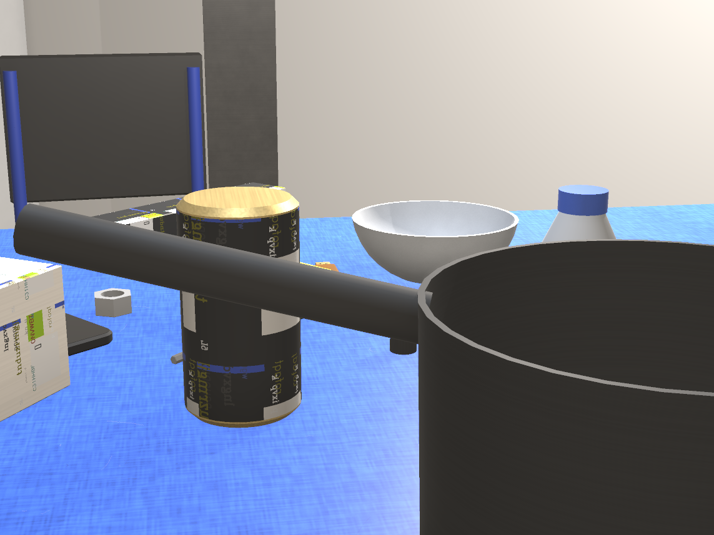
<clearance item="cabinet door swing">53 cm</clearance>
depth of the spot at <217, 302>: 56 cm.
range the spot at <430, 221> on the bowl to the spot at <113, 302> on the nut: 29 cm.
